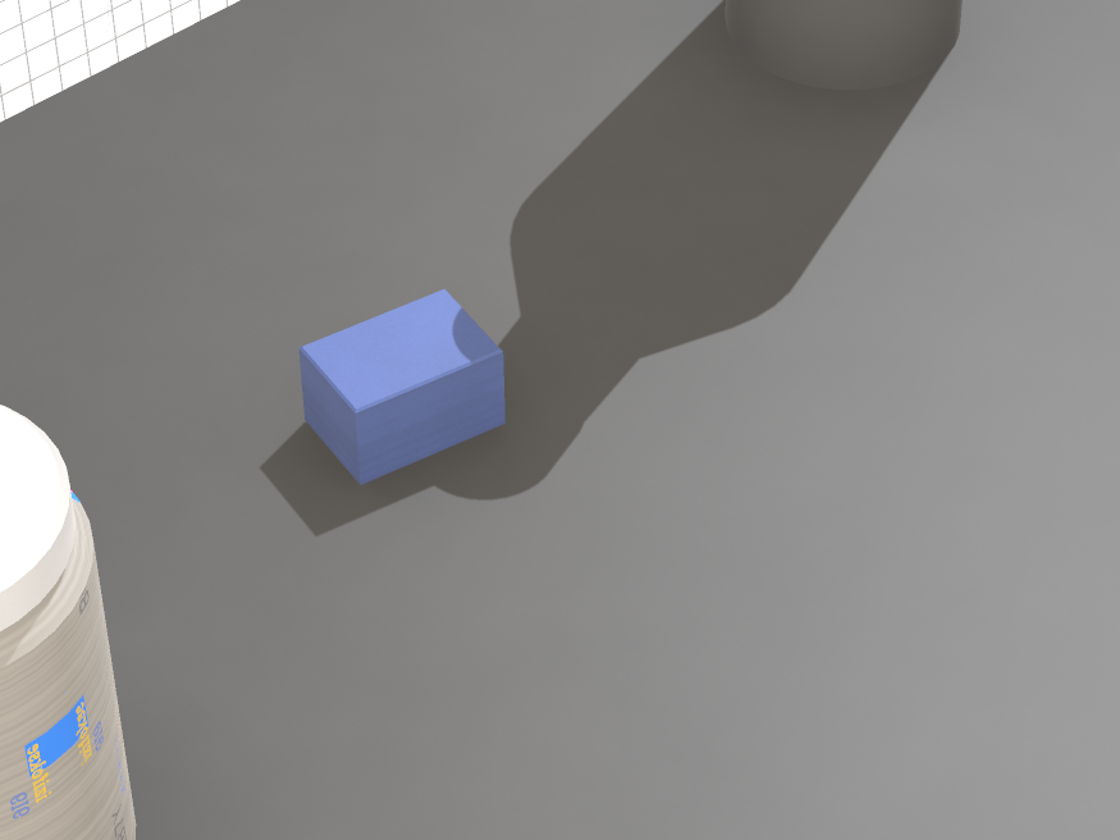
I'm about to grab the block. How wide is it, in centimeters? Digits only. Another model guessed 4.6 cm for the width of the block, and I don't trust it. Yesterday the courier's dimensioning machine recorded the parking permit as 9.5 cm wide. 4.1
